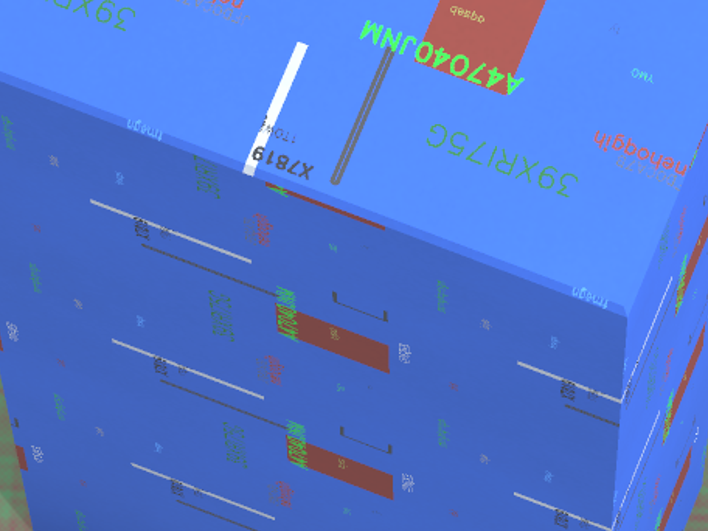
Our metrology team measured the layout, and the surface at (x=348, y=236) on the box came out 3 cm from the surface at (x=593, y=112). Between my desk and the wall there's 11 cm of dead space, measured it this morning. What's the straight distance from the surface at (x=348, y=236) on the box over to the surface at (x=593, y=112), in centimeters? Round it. 3 cm
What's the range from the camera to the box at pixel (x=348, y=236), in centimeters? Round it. about 75 cm
